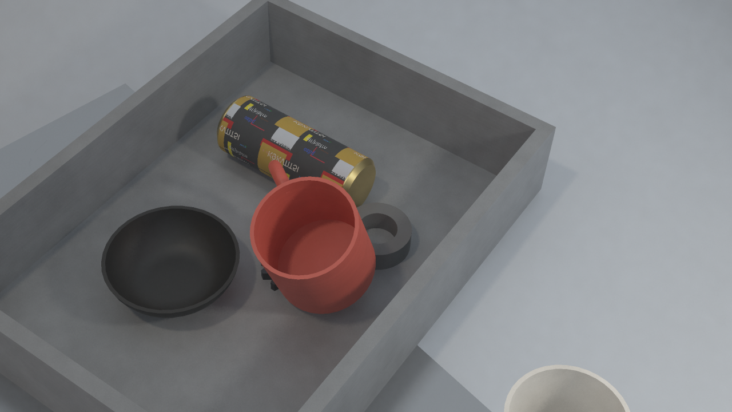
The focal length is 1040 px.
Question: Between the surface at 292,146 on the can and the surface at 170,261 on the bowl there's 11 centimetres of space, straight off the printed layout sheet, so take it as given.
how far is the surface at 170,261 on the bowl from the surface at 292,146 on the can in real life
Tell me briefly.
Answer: I get 11 centimetres.

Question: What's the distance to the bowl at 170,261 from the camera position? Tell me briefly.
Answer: That's 67.6 centimetres.

